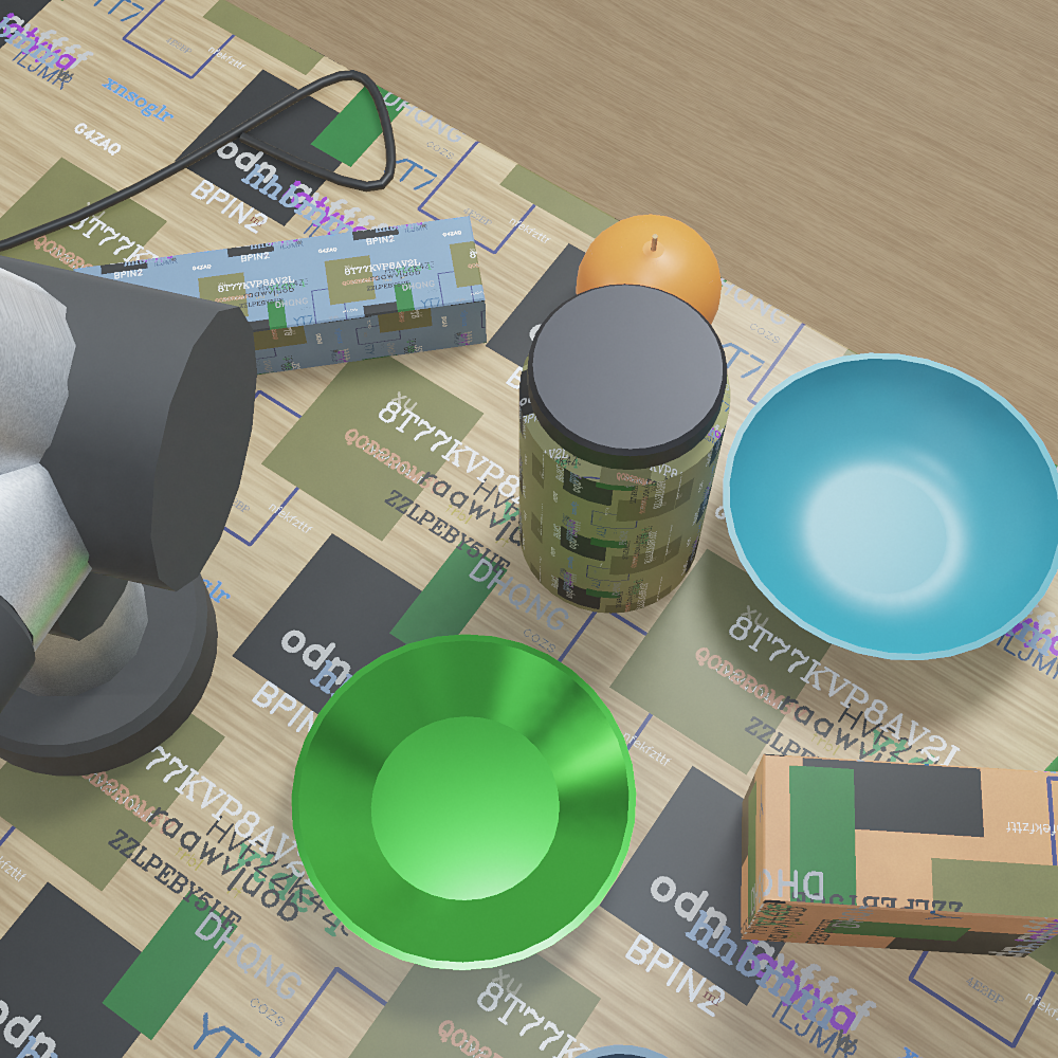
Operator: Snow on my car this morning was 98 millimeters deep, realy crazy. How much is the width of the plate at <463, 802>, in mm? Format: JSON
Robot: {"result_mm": 143}
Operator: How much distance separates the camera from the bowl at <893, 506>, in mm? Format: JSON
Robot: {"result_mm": 768}
